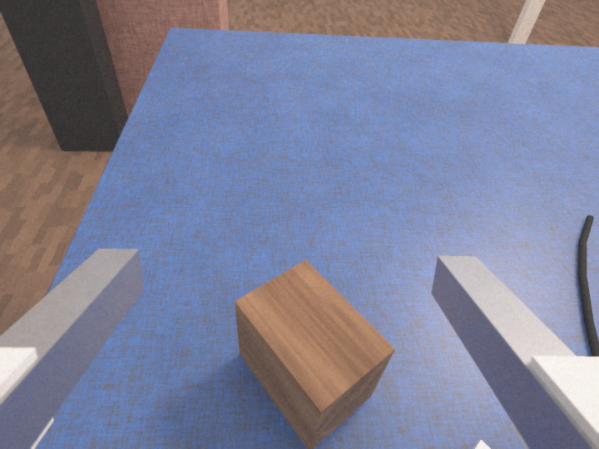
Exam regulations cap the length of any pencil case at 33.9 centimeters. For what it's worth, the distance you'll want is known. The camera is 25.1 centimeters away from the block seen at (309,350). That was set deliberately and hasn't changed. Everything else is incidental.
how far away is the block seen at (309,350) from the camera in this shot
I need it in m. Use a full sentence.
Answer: The depth at the block seen at (309,350) is 0.251 metres.
